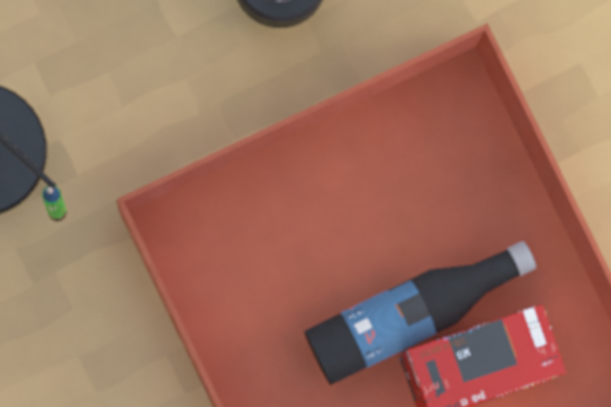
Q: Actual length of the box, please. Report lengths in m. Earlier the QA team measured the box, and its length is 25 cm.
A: 0.25
